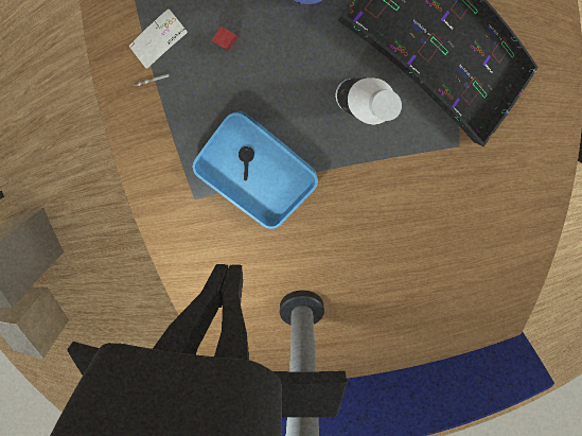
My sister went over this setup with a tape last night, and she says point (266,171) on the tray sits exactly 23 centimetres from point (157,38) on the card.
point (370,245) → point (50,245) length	157 centimetres
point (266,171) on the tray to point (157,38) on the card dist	23 centimetres
